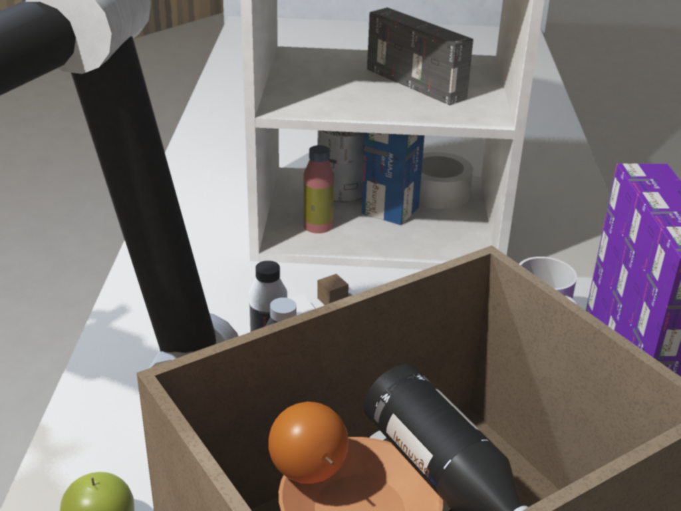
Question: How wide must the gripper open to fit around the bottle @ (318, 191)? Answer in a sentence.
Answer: I'd put it at 0.04 metres.

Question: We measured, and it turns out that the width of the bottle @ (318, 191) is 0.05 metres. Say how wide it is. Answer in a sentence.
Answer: The stated value is 0.05 metres.

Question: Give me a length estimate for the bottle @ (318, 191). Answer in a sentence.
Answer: It's 0.15 metres long.

